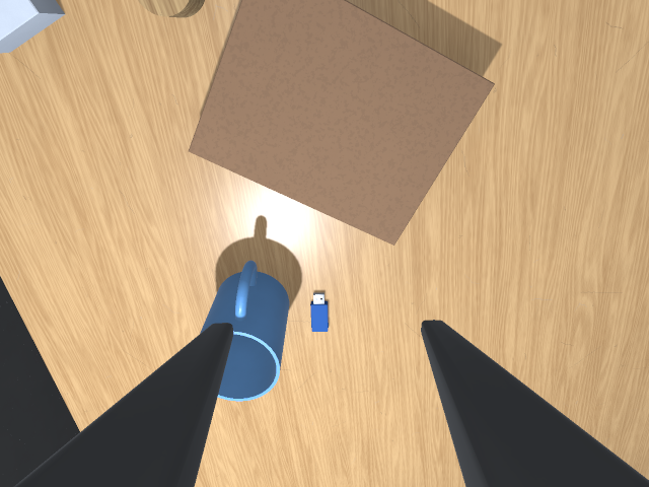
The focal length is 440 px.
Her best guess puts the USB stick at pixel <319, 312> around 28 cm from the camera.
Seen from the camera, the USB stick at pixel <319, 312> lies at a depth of 48 cm.
